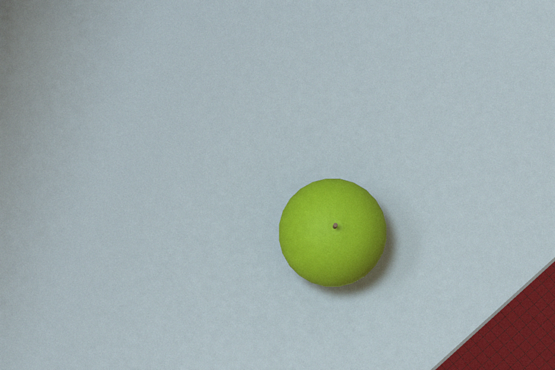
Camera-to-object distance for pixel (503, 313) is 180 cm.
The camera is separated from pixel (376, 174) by 96 cm.
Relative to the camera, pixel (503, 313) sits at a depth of 180 cm.
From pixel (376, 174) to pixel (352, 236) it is 7.6 cm.
